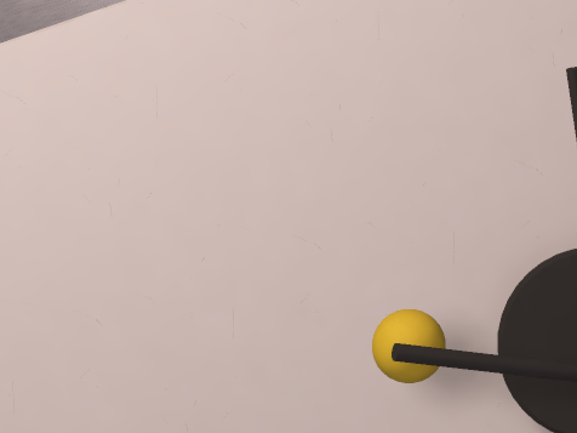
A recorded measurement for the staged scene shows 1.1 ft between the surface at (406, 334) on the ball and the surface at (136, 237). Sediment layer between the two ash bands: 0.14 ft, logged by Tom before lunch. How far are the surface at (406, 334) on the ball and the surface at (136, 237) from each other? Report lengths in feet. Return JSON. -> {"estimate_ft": 1.1}
